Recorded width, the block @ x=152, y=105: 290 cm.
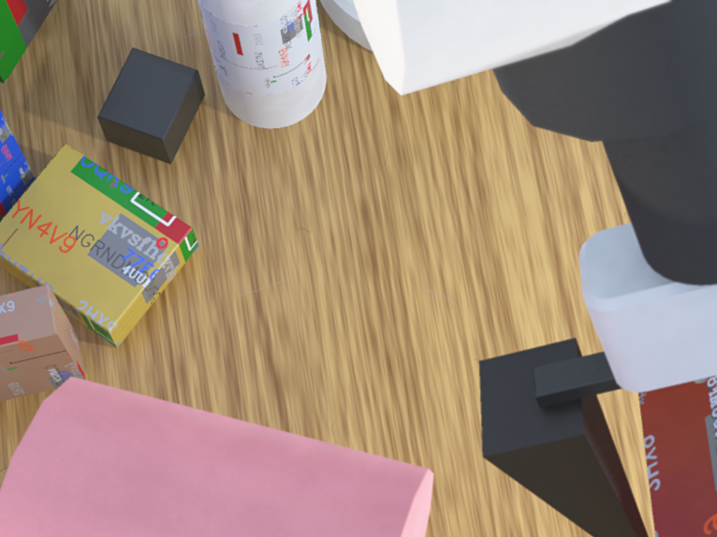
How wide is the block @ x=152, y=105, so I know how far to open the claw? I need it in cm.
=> Roughly 4.7 cm. The 290 cm figure must have the wrong number or unit.
